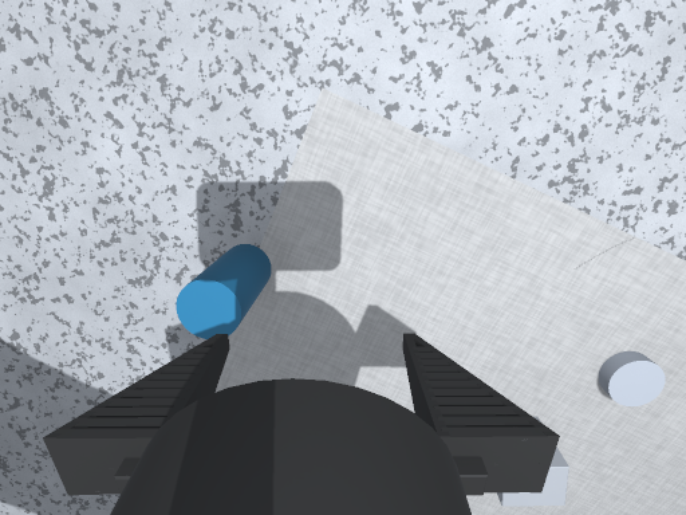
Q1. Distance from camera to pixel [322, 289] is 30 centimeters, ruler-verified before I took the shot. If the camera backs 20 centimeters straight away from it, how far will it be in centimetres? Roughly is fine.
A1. 50 centimeters

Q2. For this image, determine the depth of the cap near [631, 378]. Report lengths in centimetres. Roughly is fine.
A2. 29 centimeters

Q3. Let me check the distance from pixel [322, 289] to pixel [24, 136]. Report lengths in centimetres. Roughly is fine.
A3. 24 centimeters

